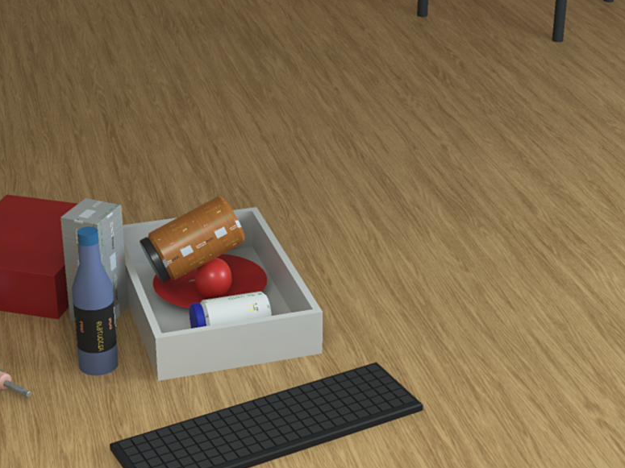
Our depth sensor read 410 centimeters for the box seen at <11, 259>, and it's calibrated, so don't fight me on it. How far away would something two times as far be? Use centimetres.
820

